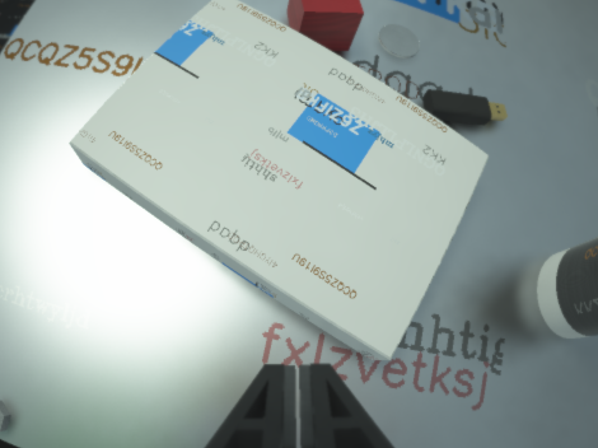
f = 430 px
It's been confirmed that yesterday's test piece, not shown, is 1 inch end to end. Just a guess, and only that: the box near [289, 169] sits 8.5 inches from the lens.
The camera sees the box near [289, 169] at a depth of 6.6 inches.
